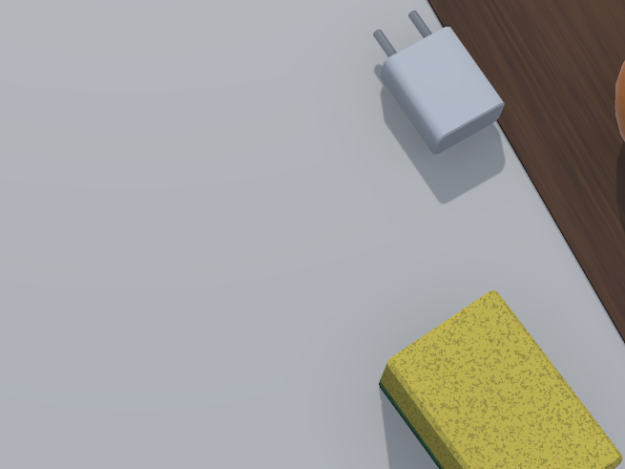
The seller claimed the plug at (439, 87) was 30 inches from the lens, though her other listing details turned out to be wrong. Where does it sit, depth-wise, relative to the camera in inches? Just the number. 30.8
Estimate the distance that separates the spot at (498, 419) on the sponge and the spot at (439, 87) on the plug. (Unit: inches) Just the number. 6
